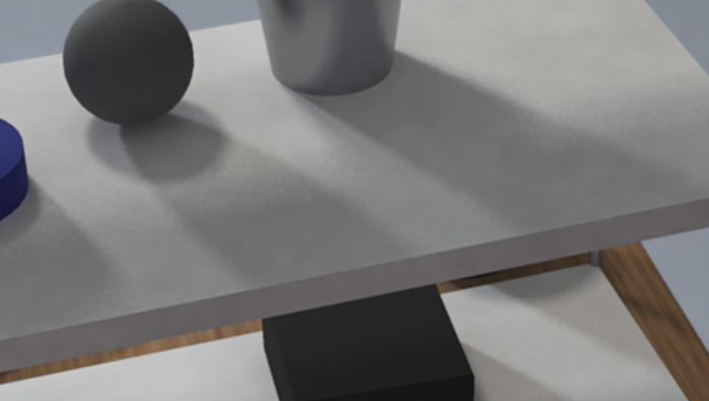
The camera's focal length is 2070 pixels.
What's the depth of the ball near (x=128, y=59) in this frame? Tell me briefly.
Its depth is about 86.8 cm.
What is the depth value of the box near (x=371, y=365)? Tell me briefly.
It's about 99.1 cm away.
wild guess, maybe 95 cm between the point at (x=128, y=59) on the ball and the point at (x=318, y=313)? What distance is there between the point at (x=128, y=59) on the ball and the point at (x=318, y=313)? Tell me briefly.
It's about 21 cm.
